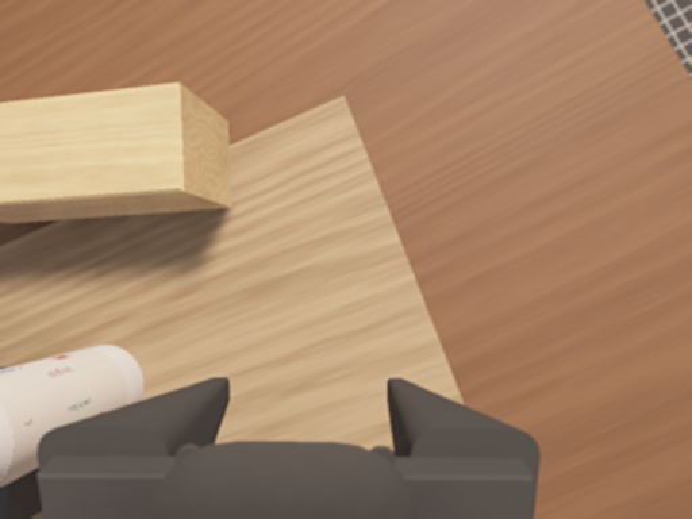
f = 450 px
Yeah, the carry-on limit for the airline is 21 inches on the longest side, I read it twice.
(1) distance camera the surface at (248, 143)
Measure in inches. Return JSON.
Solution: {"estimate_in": 10}
